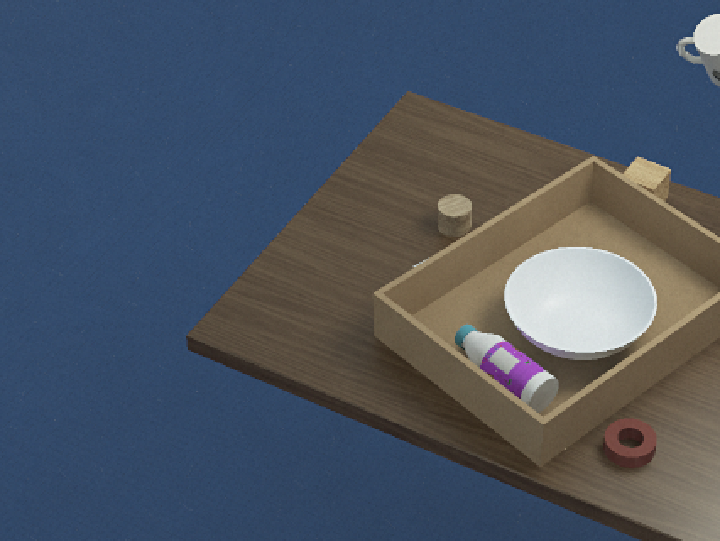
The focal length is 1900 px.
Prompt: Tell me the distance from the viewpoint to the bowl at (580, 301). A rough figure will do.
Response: 8 ft

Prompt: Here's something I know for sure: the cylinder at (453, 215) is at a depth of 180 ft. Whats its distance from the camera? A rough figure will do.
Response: I think there's been a mix-up: it looks like 8 ft, not 180 ft.

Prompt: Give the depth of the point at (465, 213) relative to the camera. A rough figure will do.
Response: 8 ft

